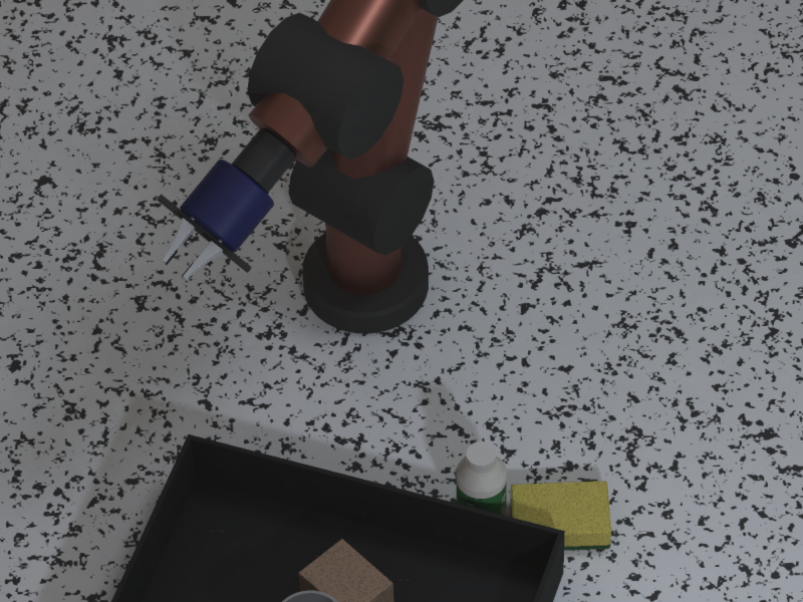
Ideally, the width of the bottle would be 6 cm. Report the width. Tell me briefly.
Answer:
Something like 5 cm.
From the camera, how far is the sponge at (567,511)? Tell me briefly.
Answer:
Looks like 327 cm.
